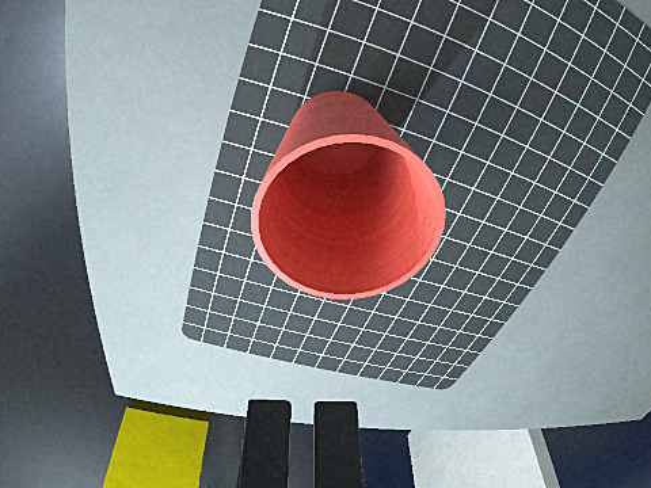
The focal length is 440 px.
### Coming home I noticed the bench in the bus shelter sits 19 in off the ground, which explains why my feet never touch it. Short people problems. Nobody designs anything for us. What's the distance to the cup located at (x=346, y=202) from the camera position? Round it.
About 10 in.

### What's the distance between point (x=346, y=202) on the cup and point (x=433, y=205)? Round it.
Straight line: 3 in.

